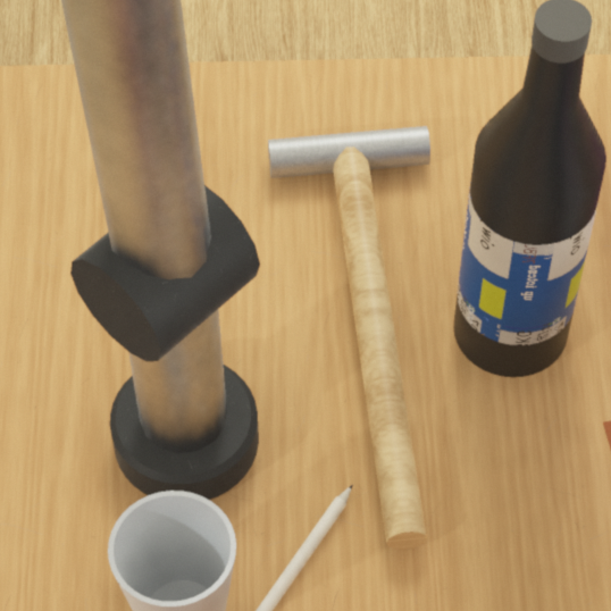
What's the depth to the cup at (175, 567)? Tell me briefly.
Roughly 1.122 meters from the viewpoint.
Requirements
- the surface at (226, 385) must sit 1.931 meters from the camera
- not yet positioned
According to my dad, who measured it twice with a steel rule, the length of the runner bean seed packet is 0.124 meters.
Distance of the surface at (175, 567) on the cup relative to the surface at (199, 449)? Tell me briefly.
Straight line: 0.075 meters.
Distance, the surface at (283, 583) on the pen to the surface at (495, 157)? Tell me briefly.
roughly 0.287 meters
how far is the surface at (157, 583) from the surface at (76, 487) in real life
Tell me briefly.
It's about 0.09 meters.
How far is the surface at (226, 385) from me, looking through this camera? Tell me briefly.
It's about 1.173 meters away.
